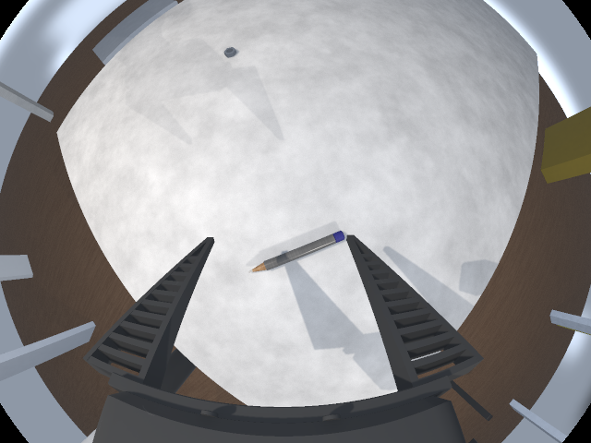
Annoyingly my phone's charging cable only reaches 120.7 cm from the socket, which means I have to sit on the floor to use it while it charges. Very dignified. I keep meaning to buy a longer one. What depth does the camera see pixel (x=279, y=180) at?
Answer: 23.3 cm.
